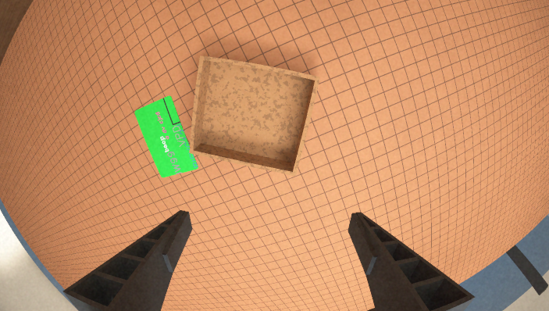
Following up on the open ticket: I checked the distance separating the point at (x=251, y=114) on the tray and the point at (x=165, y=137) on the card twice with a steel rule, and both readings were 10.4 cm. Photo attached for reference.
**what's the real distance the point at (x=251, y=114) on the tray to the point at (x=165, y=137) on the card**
10.4 cm.

